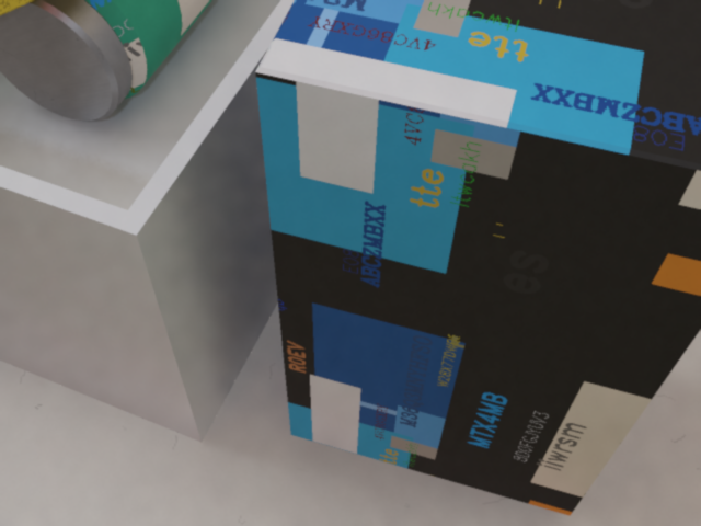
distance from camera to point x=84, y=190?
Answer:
14 inches
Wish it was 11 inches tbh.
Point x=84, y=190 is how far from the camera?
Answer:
14 inches
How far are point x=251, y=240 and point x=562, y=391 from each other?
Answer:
4.4 inches
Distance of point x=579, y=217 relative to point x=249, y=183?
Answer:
4.7 inches
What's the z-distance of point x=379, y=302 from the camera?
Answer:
8.2 inches
